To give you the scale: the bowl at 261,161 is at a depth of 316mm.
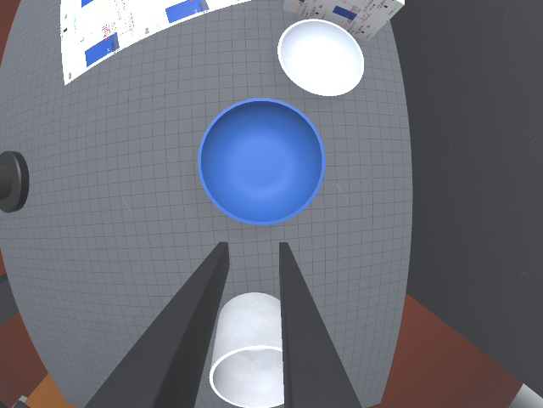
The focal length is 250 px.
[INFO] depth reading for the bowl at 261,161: 316mm
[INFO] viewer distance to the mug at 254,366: 309mm
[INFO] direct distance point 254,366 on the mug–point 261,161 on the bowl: 292mm
